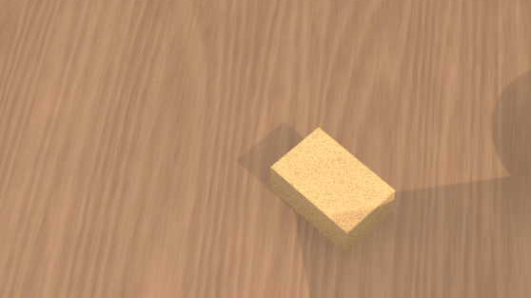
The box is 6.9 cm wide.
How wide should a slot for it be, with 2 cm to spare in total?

8.9 cm.

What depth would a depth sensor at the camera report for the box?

87.3 cm.

